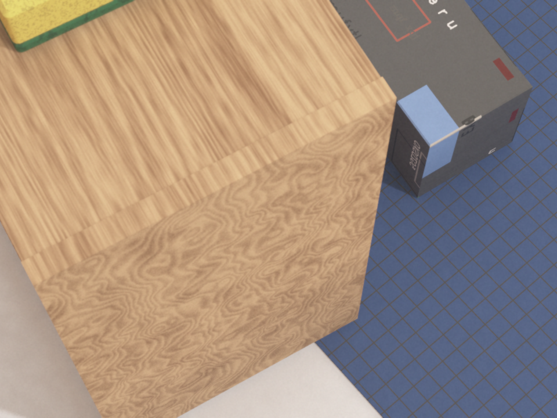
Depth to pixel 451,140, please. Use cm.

about 74.5 centimetres

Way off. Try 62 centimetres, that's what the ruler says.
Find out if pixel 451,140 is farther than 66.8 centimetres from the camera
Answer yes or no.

no

